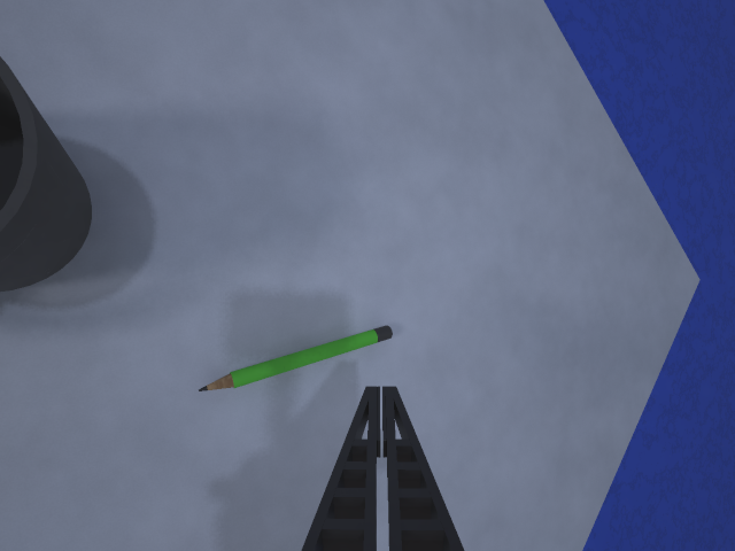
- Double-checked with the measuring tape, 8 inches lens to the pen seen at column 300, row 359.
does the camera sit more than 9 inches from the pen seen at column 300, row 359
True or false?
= False
